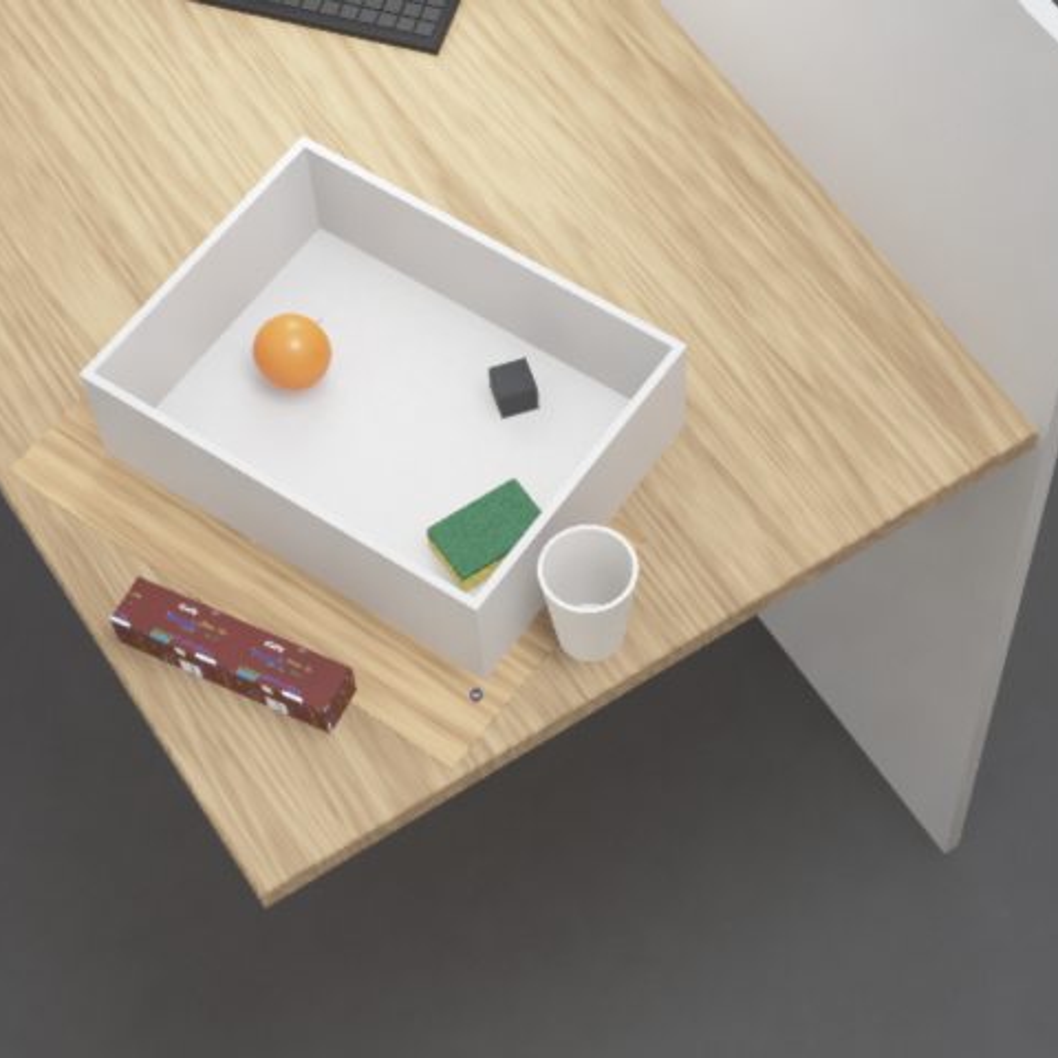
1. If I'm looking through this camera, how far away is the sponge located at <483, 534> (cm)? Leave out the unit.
211
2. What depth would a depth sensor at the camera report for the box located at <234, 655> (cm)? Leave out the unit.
204
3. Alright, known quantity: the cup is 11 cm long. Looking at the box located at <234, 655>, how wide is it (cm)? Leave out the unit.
5
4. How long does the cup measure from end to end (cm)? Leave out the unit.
11
